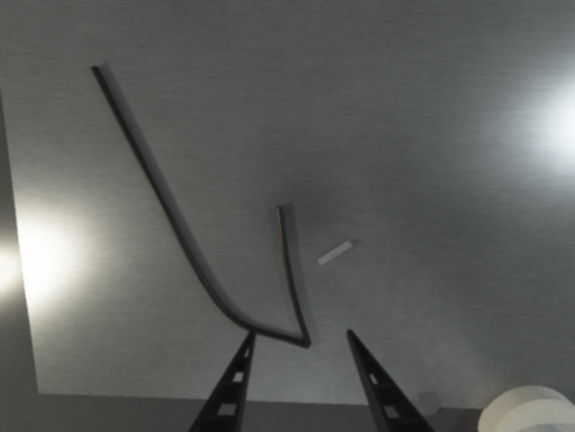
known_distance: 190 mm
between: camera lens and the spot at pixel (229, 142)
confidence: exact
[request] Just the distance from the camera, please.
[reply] 190 mm
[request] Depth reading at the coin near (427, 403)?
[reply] about 214 mm
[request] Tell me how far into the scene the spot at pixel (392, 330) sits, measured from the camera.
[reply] about 207 mm
